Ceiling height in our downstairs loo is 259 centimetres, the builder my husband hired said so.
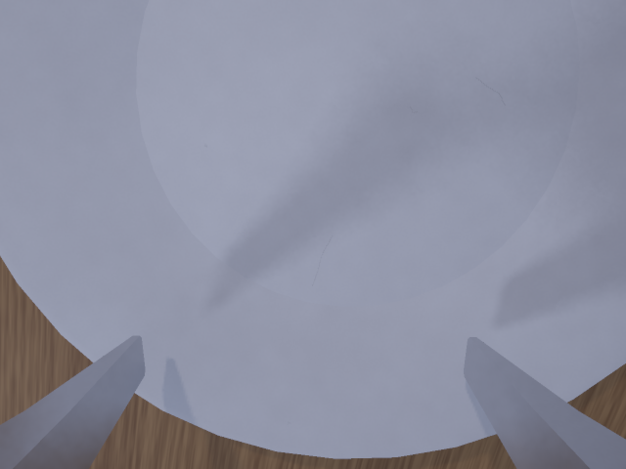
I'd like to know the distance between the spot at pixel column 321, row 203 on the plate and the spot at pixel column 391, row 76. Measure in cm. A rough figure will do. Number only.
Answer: 5
